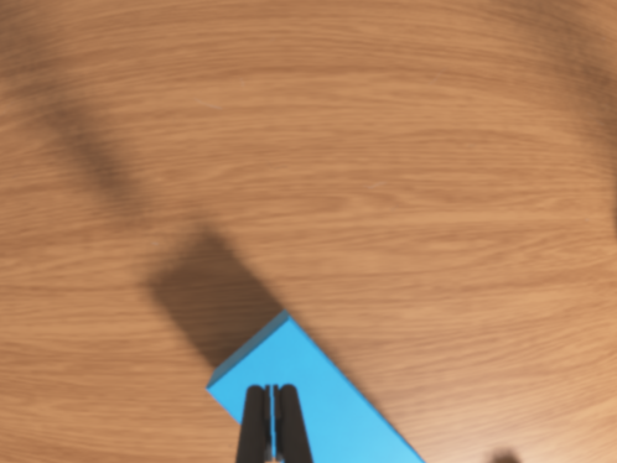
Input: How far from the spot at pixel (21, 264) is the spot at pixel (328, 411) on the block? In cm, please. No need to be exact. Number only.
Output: 18
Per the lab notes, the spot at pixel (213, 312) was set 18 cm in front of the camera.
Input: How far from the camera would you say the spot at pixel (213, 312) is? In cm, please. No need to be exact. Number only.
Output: 18
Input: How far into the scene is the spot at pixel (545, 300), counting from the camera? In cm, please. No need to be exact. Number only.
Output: 20
